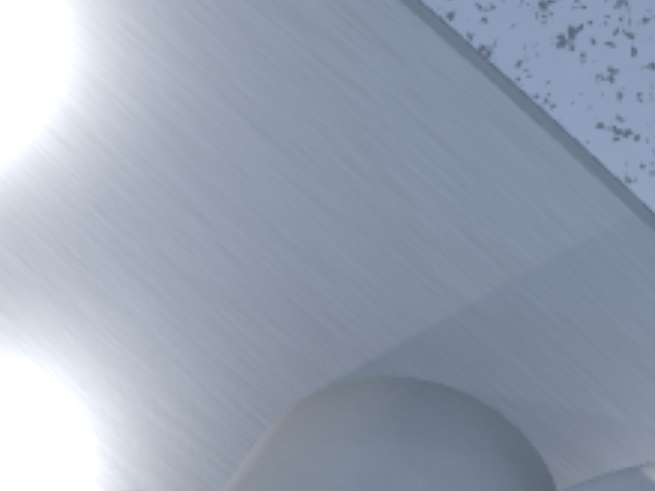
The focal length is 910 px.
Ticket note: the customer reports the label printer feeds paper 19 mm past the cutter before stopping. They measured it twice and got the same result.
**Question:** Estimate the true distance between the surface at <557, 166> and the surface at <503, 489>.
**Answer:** 56 mm.

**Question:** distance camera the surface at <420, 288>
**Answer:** 162 mm.

